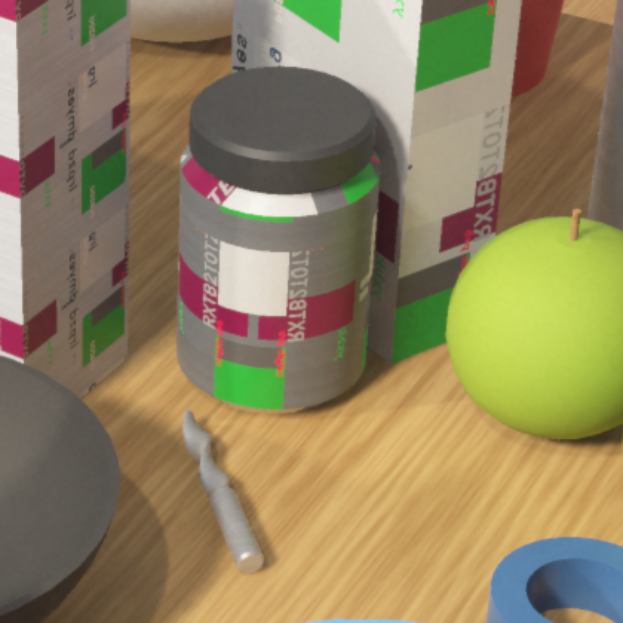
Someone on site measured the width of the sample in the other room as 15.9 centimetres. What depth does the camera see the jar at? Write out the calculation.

Actual span ≈ 6.0 cm
Edges: (180, 233), (373, 246)
Apparent span = √((373 − 180)² + (246 − 233)²) = 193 px
Focal length ≈ 2550 px
Depth = focal length × actual span ÷ apparent span = 2550 × 6.0 ÷ 193 = 79.3 cm
